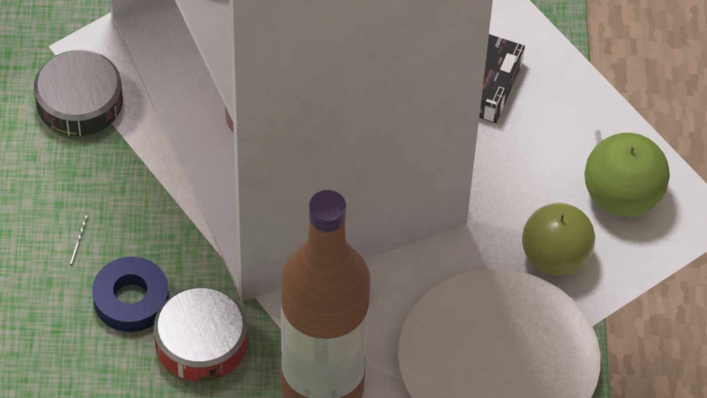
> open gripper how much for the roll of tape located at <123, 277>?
0.07 metres.
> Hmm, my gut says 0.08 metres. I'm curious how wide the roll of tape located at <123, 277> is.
0.07 metres.
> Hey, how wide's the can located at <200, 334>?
0.08 metres.
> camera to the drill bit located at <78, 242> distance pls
2.29 metres.
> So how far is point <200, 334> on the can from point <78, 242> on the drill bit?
0.17 metres.
